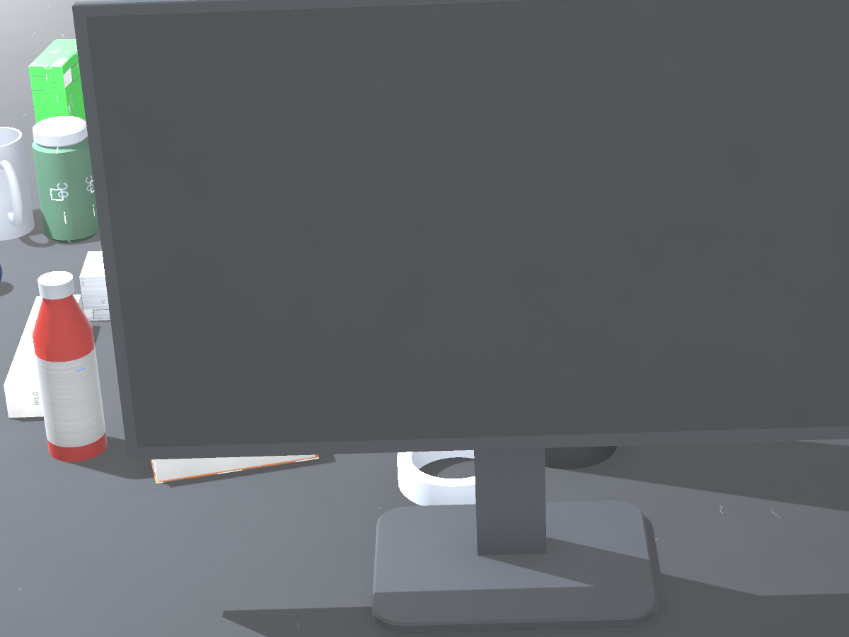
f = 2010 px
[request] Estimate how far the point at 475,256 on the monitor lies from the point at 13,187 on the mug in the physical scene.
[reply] 2.8 feet.
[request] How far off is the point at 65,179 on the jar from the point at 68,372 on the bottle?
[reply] 1.6 feet.
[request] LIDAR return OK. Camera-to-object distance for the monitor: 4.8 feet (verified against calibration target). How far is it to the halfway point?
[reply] 2.4 feet.
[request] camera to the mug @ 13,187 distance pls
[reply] 7 feet.
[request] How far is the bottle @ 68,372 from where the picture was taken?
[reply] 5.7 feet.
